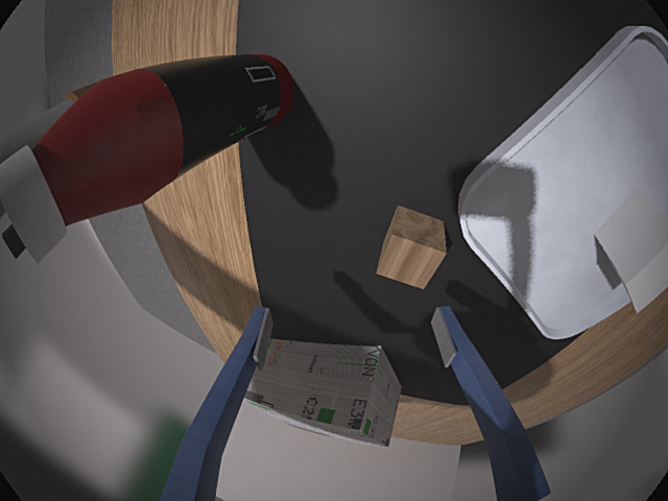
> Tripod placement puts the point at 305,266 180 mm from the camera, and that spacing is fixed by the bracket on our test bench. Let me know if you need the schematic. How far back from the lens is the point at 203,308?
approximately 311 mm
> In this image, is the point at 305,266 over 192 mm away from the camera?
no
